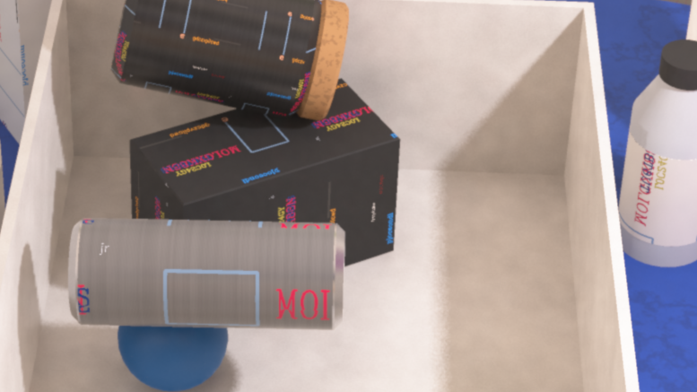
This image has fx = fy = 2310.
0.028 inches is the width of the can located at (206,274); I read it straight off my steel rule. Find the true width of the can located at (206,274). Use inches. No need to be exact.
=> Roughly 2 inches. The 0.028 inches figure must have the wrong number or unit.
